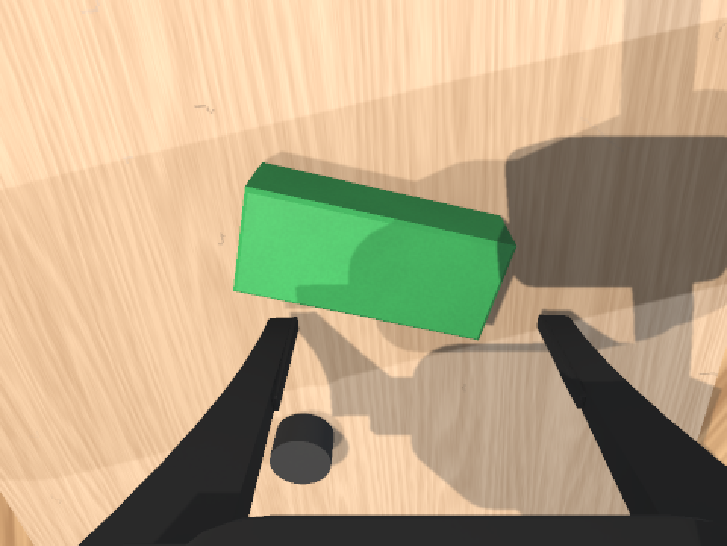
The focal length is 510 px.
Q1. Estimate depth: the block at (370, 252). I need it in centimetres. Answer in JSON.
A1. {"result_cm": 11.9}

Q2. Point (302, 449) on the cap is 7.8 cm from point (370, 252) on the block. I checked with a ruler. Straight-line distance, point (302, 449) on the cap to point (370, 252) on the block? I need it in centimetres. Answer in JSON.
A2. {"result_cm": 7.8}

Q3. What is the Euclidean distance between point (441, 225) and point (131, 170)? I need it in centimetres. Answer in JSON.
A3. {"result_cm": 8.2}

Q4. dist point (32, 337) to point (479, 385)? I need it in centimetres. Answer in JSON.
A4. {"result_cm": 14.2}

